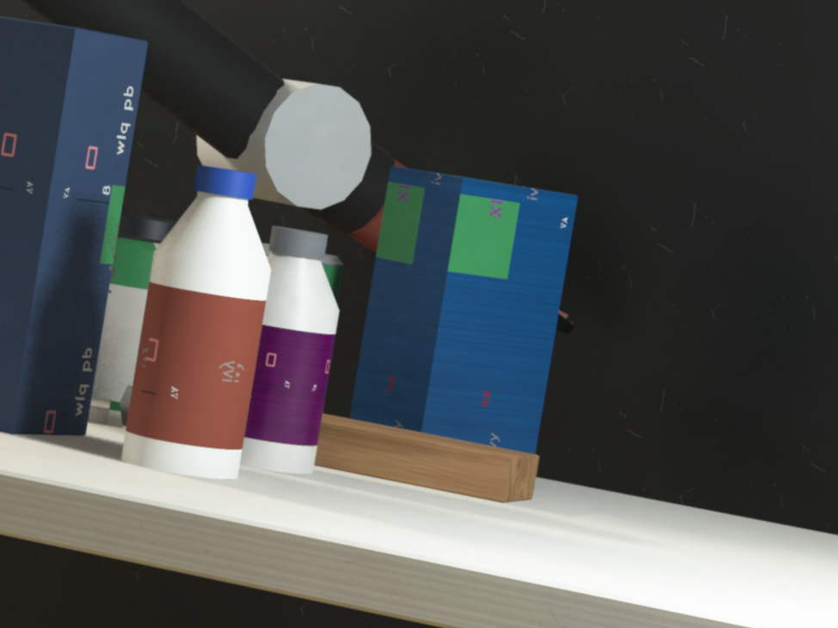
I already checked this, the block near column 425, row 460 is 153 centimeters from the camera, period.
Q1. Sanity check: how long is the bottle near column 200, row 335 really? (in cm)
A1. 12

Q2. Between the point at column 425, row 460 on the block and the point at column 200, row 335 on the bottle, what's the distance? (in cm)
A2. 16

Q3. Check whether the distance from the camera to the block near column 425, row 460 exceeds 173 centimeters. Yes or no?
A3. no

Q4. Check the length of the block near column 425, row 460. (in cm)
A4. 10

